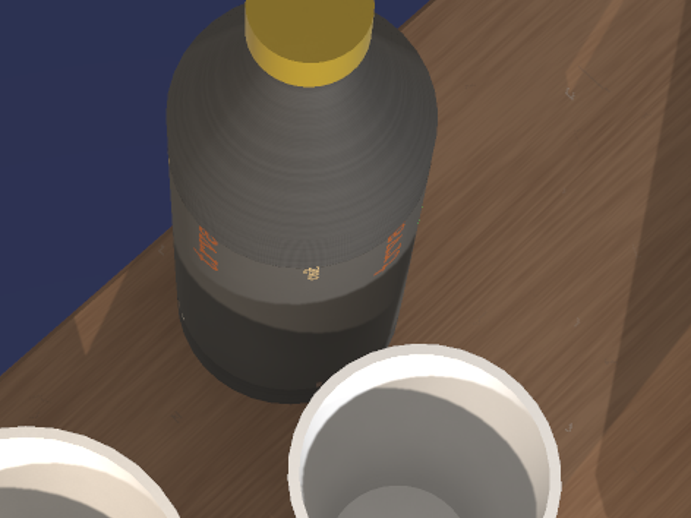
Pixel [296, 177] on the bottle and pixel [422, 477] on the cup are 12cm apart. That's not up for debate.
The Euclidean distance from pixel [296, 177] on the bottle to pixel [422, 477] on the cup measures 12cm.
